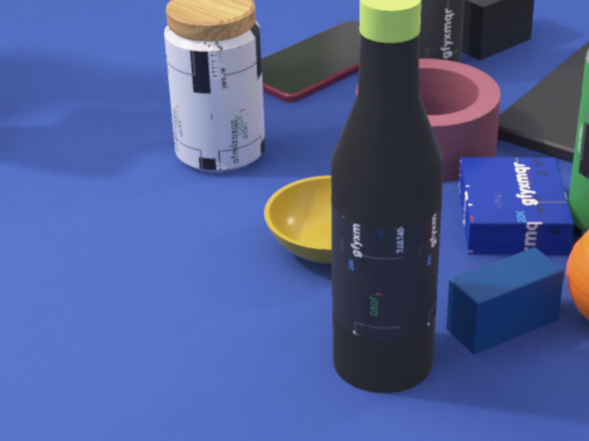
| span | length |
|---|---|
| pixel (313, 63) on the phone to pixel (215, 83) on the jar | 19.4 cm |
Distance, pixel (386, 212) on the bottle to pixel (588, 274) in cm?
15.4 cm
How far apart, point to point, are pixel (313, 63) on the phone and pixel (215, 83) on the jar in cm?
19.4 cm
